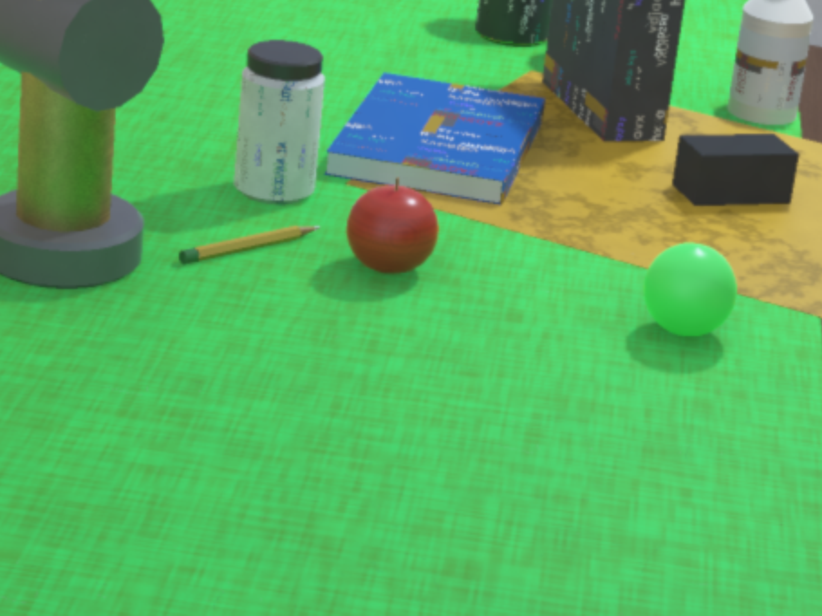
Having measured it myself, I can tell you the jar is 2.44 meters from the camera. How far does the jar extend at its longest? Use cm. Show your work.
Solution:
Depth = 244.0 cm (from the question)
Edges: (271, 203), (286, 40)
Apparent span = sqrt((286 - 271)**2 + (203 - 40)**2) = 164 px
Focal length ~ 2250 px
True span = depth * apparent span / focal length = 244.0 * 164 / 2250 = 17.8 cm
